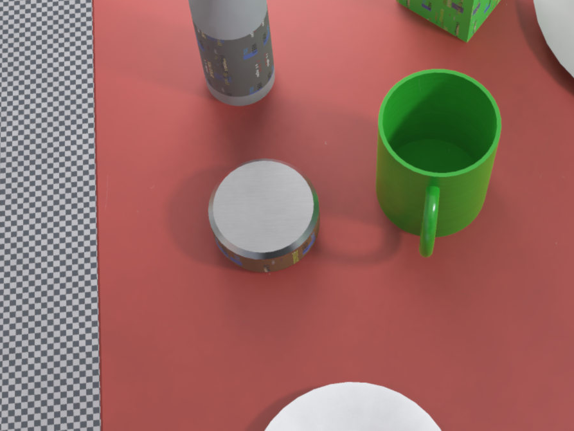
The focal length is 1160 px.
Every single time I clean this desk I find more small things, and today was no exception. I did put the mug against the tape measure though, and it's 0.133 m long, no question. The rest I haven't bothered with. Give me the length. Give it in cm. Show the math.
Physical size = 13.3 cm (given)
So the length is 13.3 cm.
